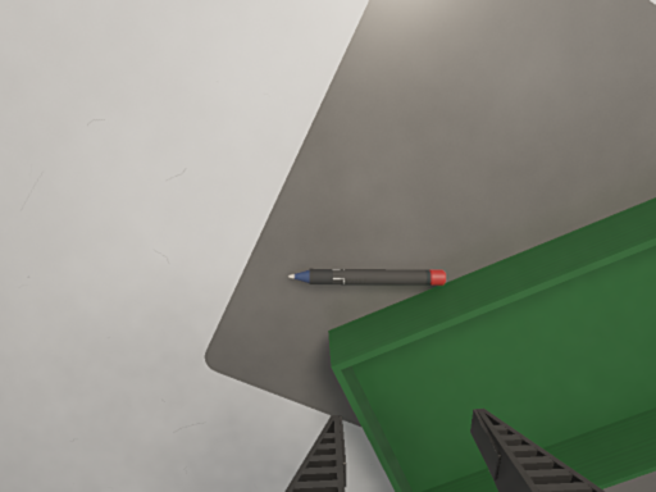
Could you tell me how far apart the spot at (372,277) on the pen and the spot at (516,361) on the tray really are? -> 5.2 inches
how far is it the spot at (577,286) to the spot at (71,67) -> 13.4 inches
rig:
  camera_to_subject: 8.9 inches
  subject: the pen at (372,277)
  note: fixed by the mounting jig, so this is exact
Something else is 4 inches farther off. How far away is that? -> 12.9 inches
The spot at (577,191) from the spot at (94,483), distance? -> 16.4 inches
